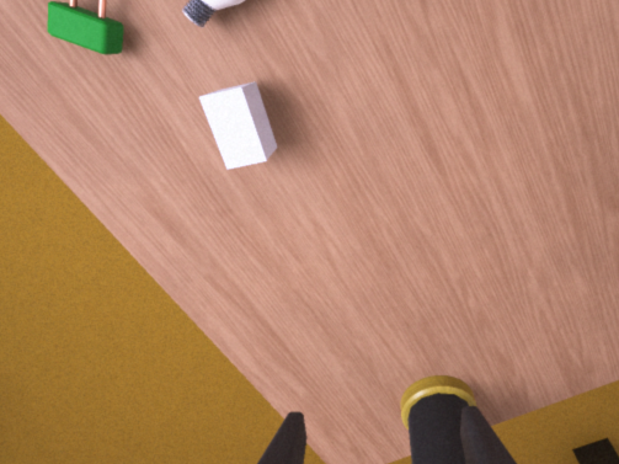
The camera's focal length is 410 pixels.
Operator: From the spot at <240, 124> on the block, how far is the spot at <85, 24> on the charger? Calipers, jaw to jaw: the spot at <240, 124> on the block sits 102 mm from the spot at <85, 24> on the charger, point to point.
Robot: 102 mm
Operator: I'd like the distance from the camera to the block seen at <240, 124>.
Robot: around 263 mm
